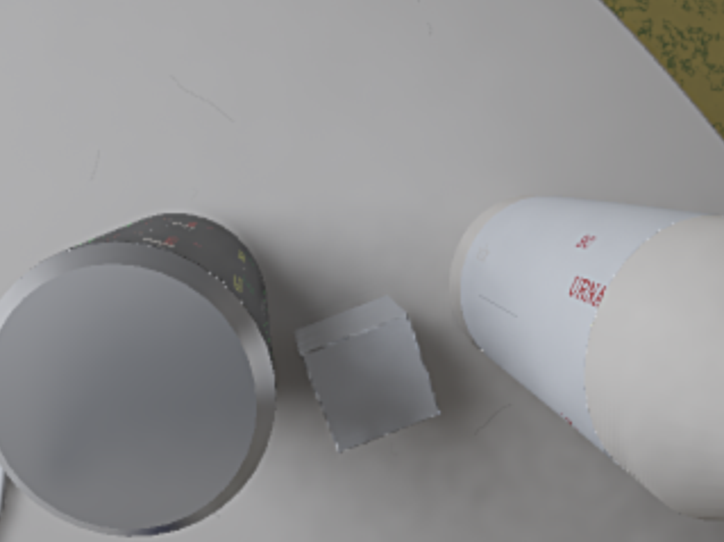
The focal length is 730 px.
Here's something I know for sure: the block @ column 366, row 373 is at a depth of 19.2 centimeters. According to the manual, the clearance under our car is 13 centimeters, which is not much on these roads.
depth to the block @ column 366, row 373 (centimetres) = 19.2
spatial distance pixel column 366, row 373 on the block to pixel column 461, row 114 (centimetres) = 8.4
